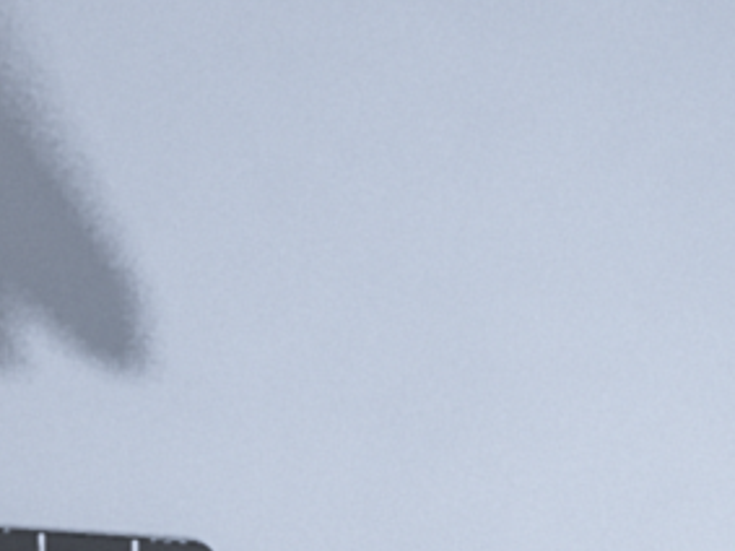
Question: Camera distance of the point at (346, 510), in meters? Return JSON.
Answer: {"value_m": 0.155}

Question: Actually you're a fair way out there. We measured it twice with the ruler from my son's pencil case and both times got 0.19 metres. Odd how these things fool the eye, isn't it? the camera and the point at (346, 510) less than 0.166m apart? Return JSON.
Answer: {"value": false}

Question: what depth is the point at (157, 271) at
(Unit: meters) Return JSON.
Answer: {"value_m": 0.169}

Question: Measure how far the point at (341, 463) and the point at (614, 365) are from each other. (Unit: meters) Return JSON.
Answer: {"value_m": 0.05}

